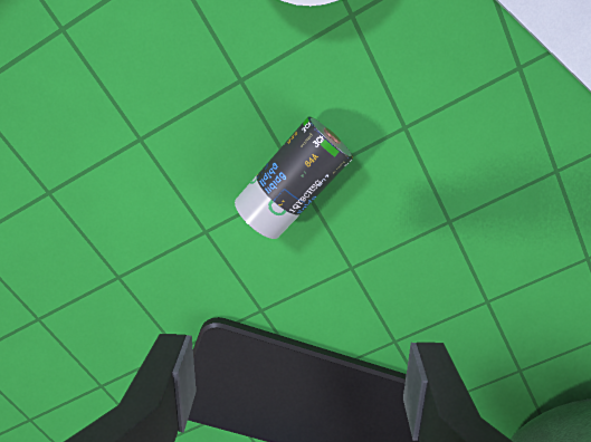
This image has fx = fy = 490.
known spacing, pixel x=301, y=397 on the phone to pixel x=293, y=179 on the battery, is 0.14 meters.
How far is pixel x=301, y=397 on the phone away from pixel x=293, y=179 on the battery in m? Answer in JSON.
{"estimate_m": 0.14}
